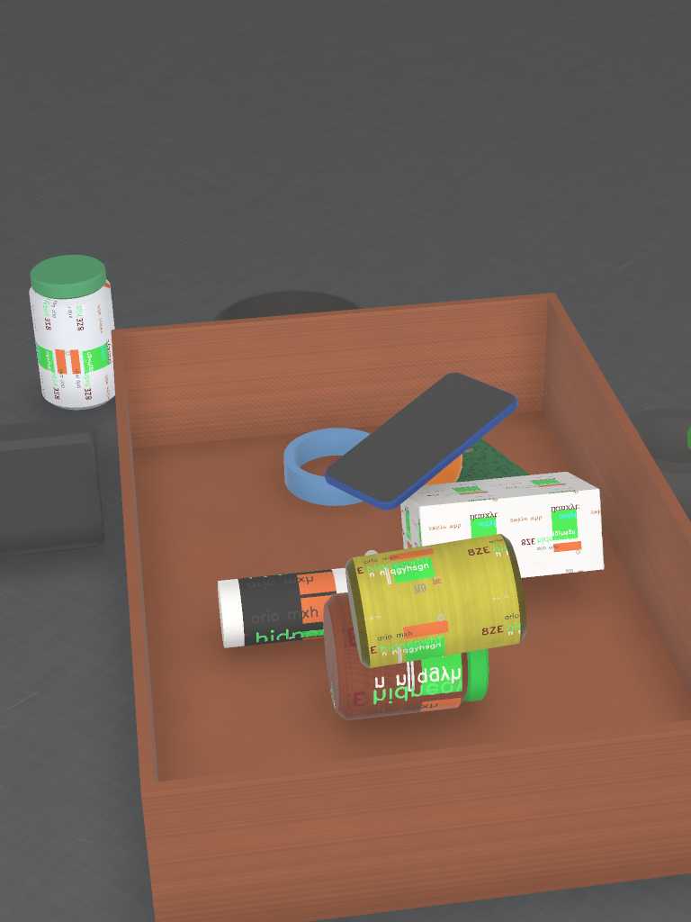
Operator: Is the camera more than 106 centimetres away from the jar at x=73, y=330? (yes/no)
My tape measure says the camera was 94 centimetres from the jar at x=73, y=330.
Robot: no
